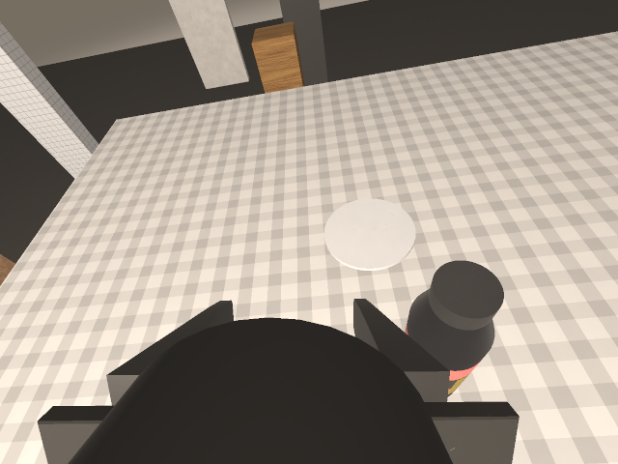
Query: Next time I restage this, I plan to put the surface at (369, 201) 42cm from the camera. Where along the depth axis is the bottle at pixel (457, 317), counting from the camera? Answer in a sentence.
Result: It's roughly 13.5cm from the lens.
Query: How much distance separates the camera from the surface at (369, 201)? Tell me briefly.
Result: Approximately 35.8cm.
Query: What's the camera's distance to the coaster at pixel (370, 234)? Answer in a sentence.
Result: It's about 32.7cm away.
